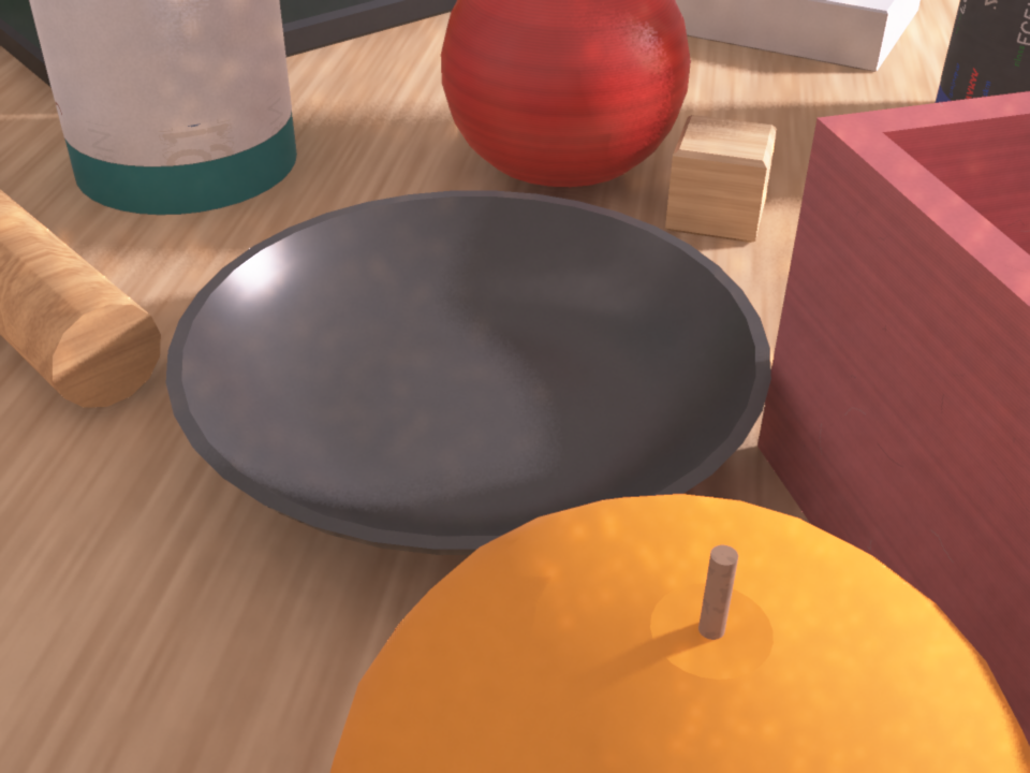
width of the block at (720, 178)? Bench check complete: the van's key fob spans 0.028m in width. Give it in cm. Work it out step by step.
Distance ≈ 30.1 cm
Opposite edges: (671, 170), (766, 184)
Span in the image = √((766 - 671)² + (184 - 170)²) = 96 px
Focal length ≈ 1150 px
Actual span = distance × span in the image / focal length = 30.1 × 96 / 1150 = 2.5 cm
